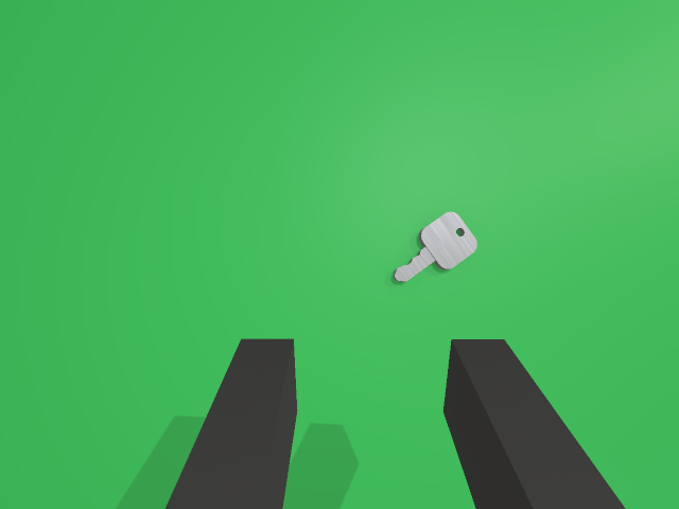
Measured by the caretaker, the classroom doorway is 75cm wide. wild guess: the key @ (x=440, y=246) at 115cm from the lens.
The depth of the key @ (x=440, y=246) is 17cm.
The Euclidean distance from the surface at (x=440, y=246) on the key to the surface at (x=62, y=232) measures 16cm.
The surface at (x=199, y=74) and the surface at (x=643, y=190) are 23cm apart.
